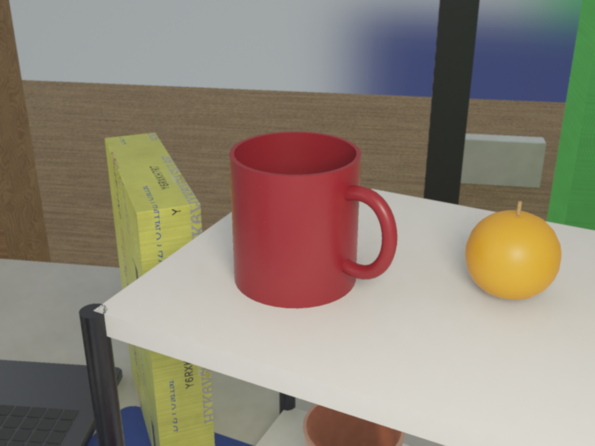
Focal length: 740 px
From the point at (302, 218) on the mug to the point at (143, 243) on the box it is 8.1 in.
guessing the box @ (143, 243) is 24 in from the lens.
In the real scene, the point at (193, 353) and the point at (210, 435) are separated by 11.7 in, point to point.
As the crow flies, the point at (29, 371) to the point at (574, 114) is 63.9 in.
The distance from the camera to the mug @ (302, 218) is 18.2 in.
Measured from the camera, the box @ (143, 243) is 24.3 in away.
